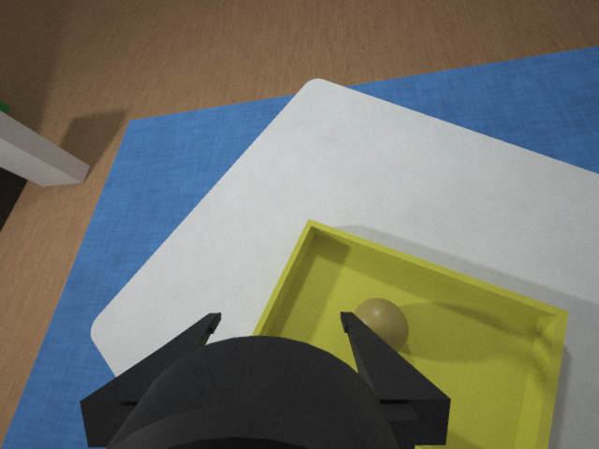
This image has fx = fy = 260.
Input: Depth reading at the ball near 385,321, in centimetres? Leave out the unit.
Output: 16.8
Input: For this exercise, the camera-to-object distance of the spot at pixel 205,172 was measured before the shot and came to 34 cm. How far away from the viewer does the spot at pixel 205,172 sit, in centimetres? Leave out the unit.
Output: 34
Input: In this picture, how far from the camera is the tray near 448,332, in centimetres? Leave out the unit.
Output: 20.8
